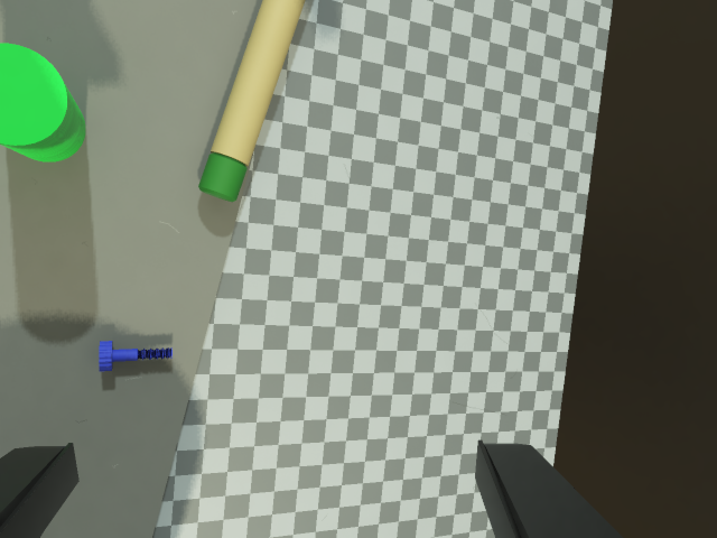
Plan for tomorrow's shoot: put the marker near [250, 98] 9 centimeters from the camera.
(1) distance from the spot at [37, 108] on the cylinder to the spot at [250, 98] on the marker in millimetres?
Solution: Roughly 68 millimetres.
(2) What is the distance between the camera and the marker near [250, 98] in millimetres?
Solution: Approximately 177 millimetres.
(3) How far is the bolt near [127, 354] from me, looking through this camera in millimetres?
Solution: Estimated at 177 millimetres.
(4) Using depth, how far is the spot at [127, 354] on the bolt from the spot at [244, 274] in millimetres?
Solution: My estimate is 47 millimetres.
